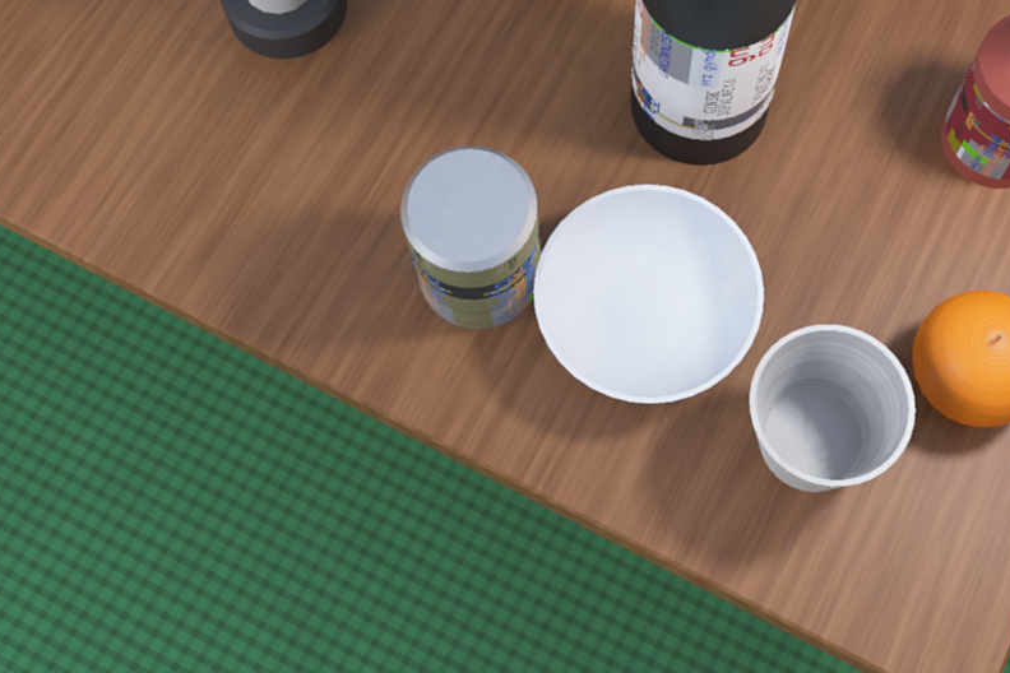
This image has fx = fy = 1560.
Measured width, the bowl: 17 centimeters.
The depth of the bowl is 121 centimeters.
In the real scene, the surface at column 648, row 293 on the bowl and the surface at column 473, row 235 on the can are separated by 19 centimeters, point to point.
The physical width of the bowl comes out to 17 centimeters.
